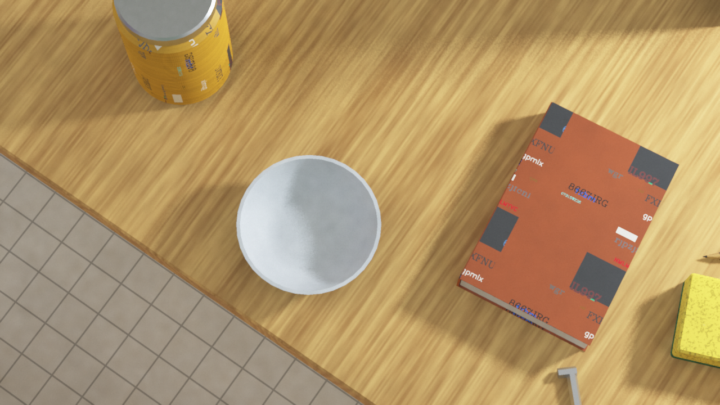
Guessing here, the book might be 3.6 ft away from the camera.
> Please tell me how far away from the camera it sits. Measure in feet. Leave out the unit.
4.2
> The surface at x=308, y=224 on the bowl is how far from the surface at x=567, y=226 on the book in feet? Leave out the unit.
0.7
